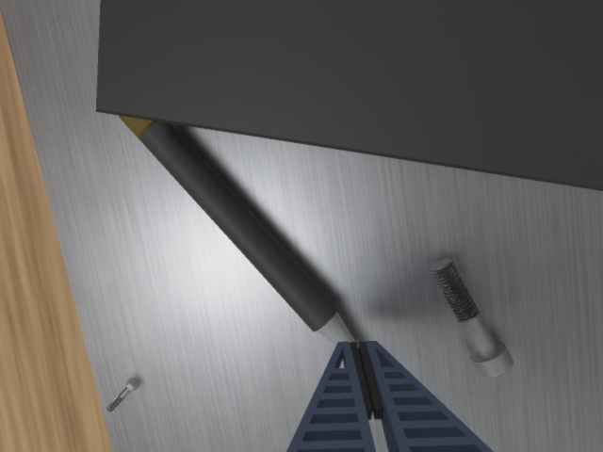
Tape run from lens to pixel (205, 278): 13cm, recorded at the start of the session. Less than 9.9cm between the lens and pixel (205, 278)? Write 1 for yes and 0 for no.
0
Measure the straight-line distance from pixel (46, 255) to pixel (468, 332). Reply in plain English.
I get 12.3cm.
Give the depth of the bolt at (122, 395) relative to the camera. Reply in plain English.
That's 14cm.
